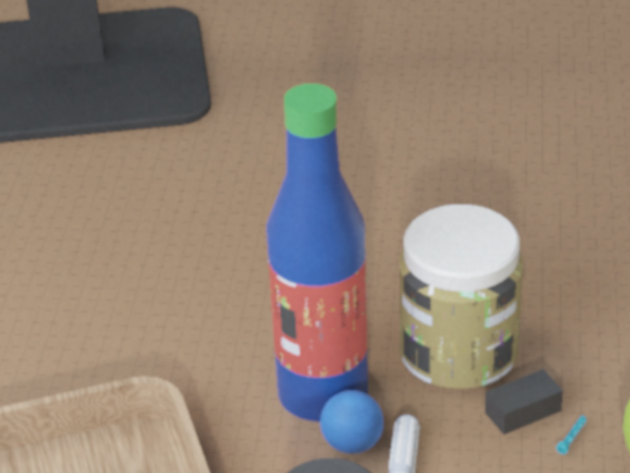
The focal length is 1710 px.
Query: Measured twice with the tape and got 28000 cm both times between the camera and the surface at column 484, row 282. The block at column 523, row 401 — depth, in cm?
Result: Roughly 108.3 cm.
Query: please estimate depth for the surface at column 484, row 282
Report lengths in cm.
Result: 28000 cm can't be right. It looks like about 106.3 cm.
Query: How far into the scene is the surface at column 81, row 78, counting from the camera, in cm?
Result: Roughly 140.8 cm.
